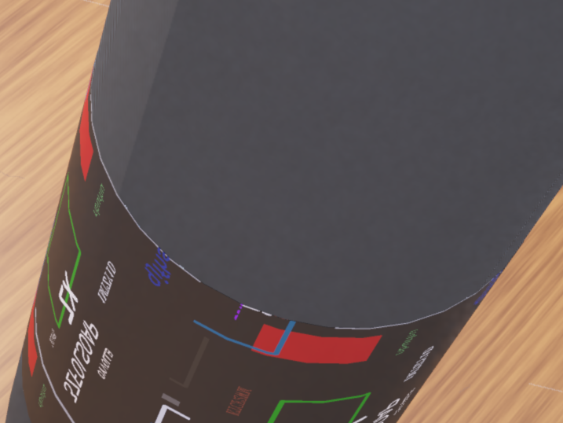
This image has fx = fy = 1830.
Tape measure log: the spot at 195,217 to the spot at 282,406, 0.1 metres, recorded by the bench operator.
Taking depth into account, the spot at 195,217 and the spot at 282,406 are 0.1 metres apart.
